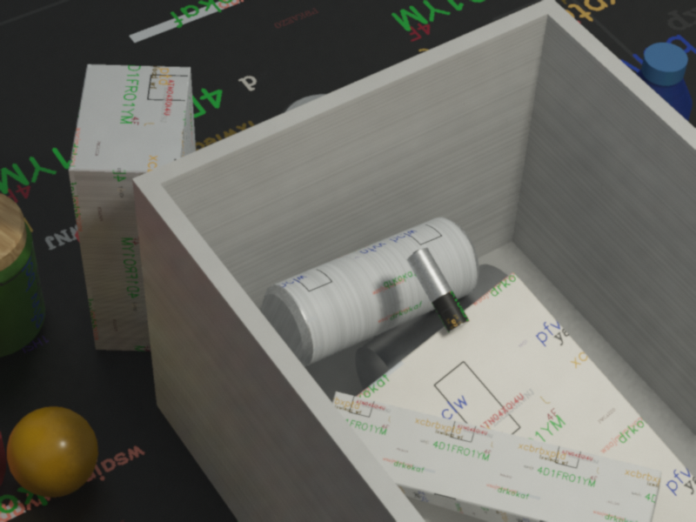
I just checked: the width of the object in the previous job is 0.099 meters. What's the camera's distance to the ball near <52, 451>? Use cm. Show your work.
Real span ~ 5.6 cm
Edge pixels: (20, 483), (84, 419)
Span in the image = sqrt((84 - 20)**2 + (483 - 419)**2) = 91 px
Focal length ~ 1620 px
Depth = focal length * real span / span in the image = 1620 * 5.6 / 91 = 99.7 cm
